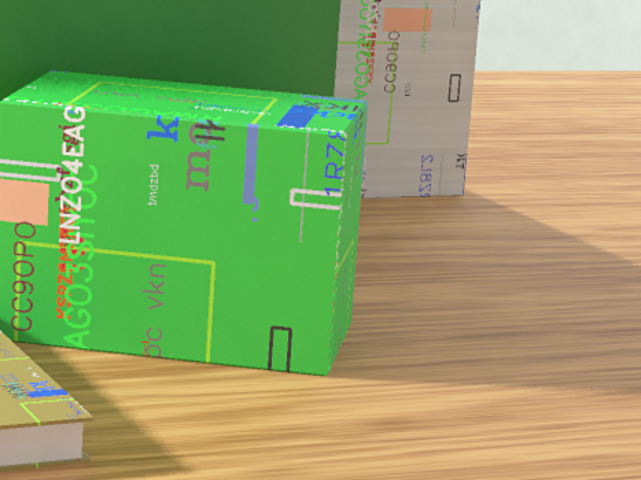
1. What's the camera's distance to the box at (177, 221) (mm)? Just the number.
580
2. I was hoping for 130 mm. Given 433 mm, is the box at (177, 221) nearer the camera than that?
Nope
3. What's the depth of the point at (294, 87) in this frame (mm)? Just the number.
661
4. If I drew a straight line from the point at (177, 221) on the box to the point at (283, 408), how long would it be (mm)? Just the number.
62
